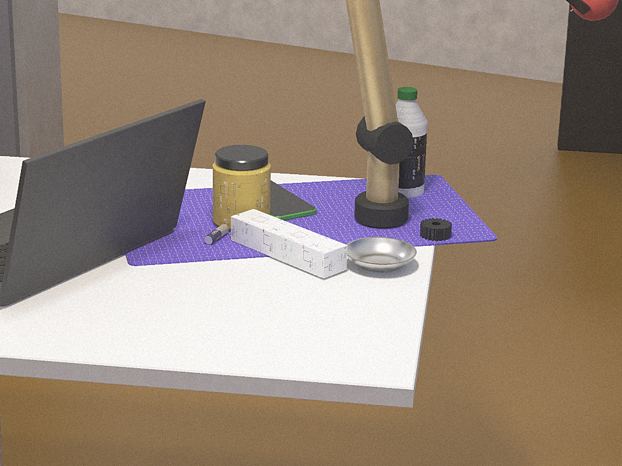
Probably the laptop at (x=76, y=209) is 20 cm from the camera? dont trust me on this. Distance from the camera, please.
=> around 194 cm
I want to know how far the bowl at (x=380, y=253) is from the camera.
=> around 211 cm
